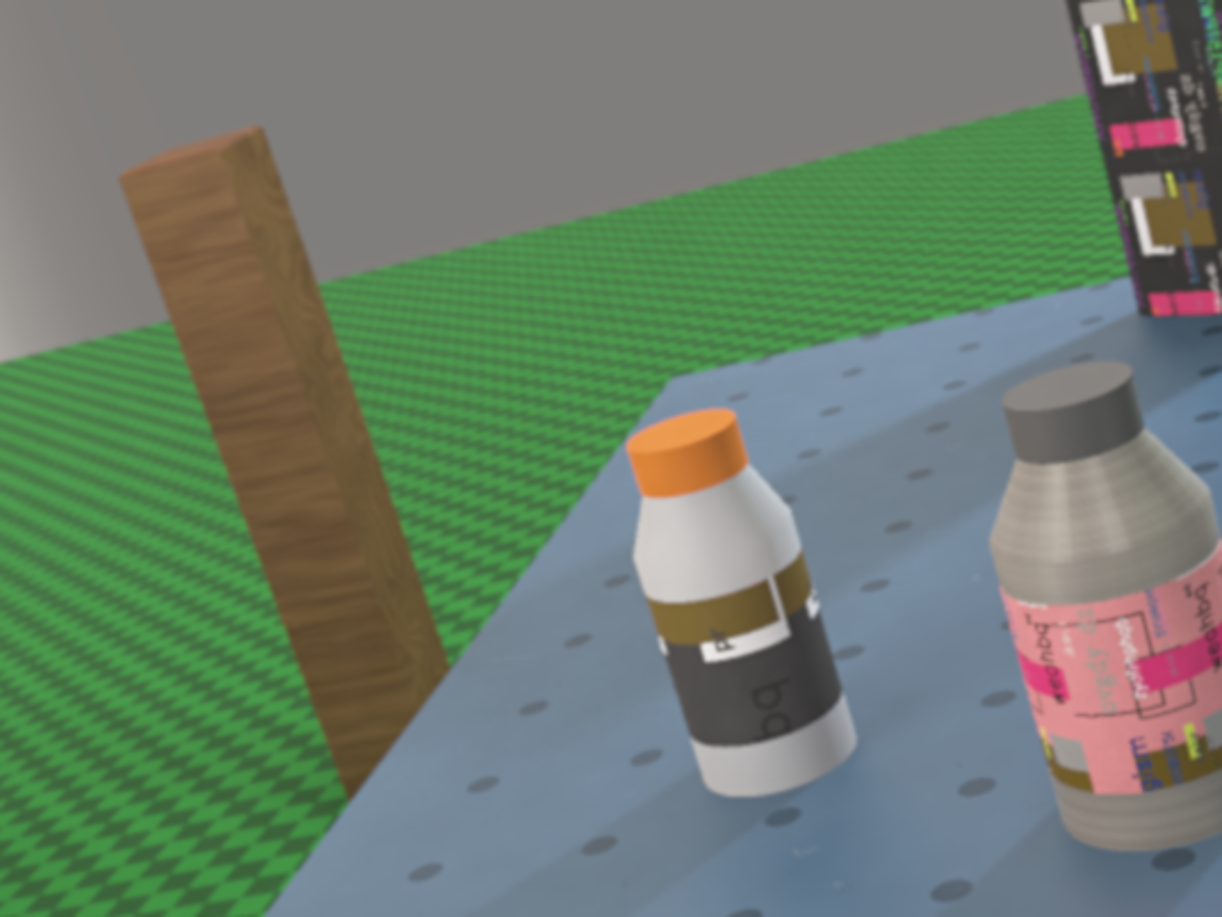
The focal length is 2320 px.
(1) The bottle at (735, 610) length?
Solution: Approx. 10.3 centimeters
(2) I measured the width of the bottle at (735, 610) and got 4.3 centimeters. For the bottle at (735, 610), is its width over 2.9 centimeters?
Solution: Yes
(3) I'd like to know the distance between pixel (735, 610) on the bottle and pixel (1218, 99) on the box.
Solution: Approx. 38.1 centimeters
